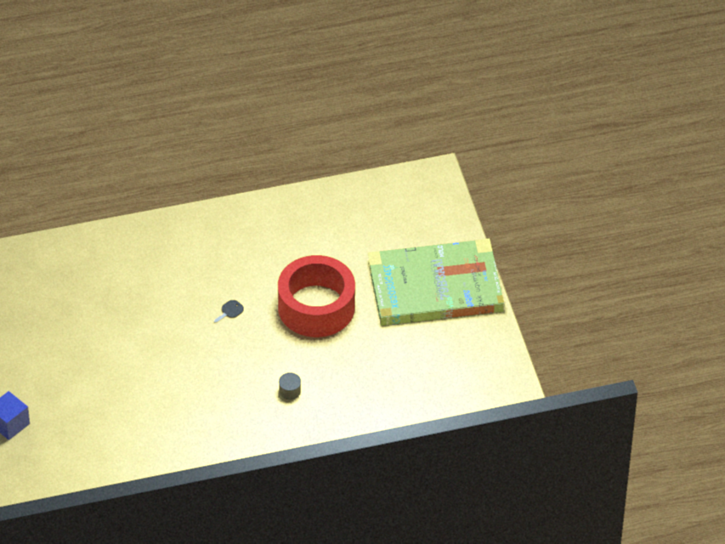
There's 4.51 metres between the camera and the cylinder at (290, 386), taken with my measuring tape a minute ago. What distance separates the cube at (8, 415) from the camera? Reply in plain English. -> That's 4.45 metres.
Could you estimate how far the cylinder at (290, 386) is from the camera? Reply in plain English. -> It's 4.51 metres, as stated.
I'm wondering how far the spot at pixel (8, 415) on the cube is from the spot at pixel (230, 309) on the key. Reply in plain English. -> I get 0.36 metres.
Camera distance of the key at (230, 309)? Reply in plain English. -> It's 4.62 metres away.
